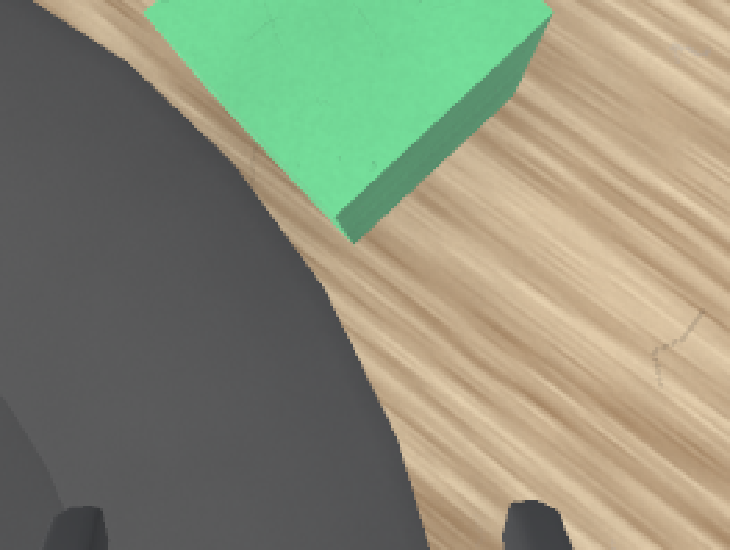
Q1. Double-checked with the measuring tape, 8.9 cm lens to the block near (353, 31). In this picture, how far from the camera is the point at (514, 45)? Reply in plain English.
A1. 8.8 cm from the camera.

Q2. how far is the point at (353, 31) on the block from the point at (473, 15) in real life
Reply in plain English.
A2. Straight line: 1.4 cm.

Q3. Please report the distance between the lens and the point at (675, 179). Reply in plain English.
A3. That's 12 cm.

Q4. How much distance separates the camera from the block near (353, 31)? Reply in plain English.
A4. It's 8.9 cm away.

